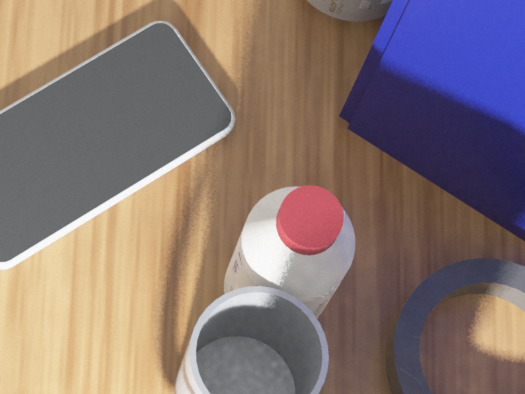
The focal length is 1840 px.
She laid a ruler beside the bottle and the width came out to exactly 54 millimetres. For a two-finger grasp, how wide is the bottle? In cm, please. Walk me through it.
Real span ≈ 5.4 cm (your figure)
There's nothing to calculate: the width is 5.4 cm.
